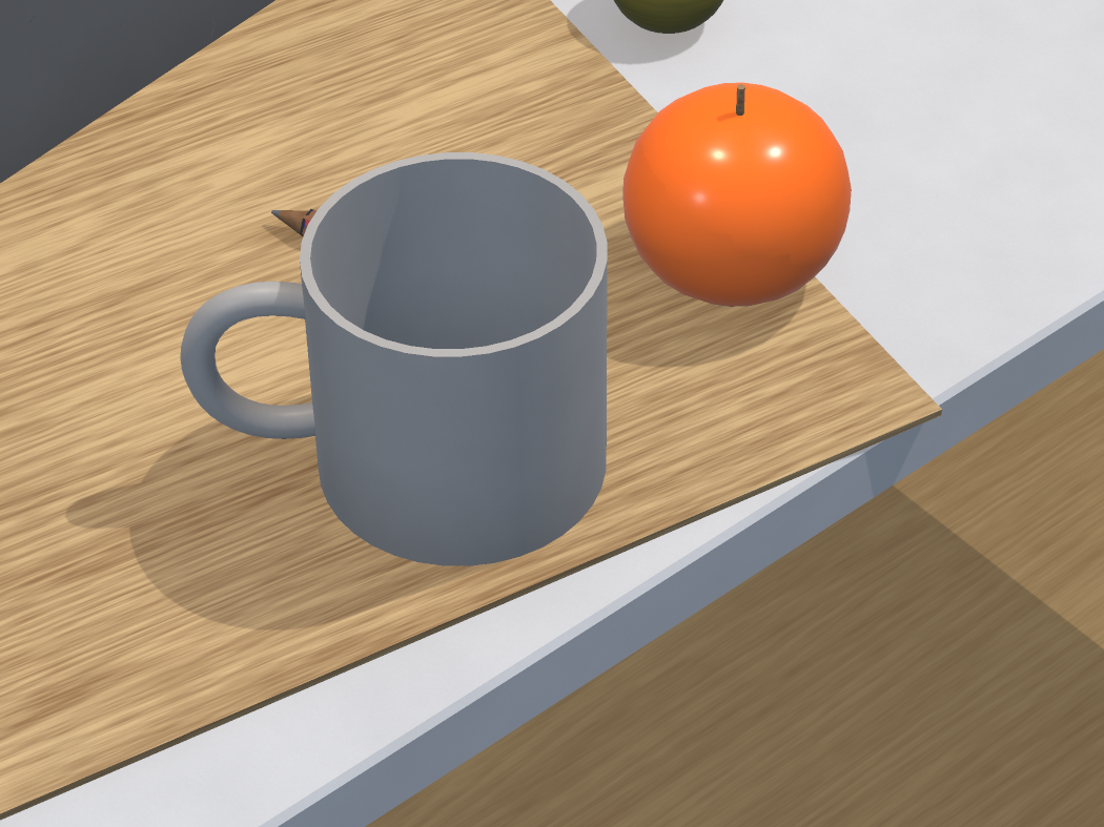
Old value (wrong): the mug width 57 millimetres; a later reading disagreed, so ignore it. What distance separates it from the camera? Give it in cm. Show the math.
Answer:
Physical size ≈ 11.5 cm
Edges: (306, 231), (604, 475)
Size in pixels = √((604 - 306)² + (475 - 231)²) = 385 px
Focal length ≈ 3090 px
Distance = focal length · physical size / size in pixels = 3090 · 11.5 / 385 = 92.3 cm
